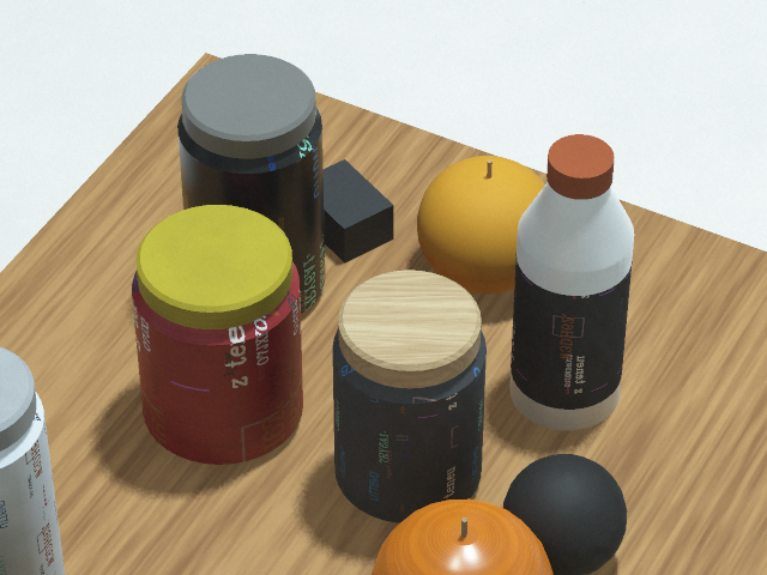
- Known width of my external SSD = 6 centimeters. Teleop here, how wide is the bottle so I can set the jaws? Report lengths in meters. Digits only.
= 0.05
